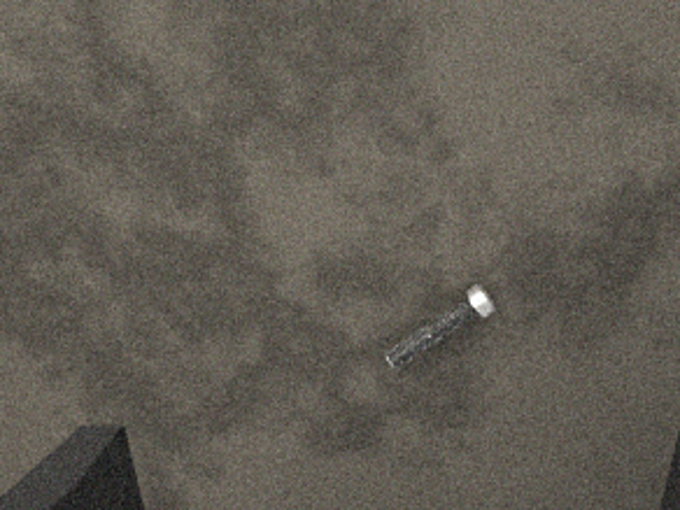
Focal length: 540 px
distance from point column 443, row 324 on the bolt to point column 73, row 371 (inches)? approximately 6.1in
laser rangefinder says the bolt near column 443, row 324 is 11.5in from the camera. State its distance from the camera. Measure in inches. 11.5in
